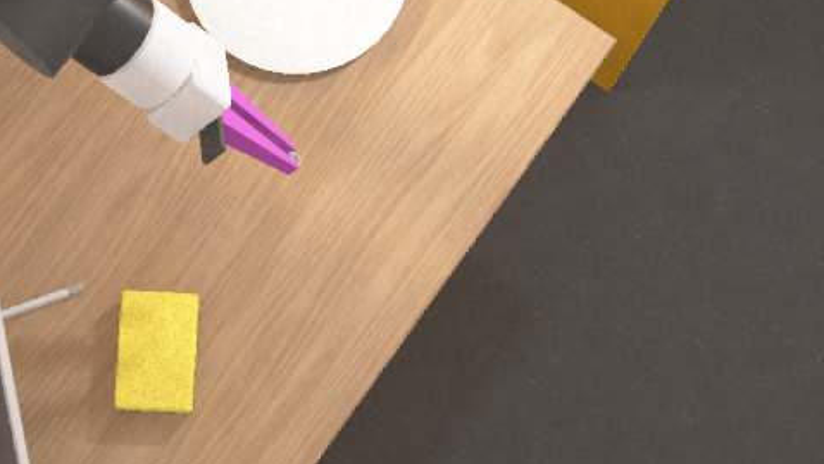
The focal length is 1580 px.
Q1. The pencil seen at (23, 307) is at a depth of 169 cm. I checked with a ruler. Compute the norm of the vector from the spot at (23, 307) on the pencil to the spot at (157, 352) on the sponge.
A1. 16 cm

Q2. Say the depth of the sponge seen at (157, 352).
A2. 165 cm

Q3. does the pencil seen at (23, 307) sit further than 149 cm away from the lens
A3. yep

